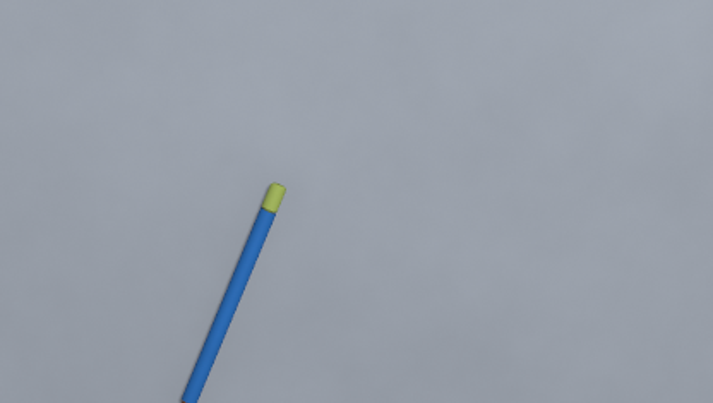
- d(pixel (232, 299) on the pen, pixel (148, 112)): 85mm
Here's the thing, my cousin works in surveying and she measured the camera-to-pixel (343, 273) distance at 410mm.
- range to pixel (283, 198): 400mm
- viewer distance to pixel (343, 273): 410mm
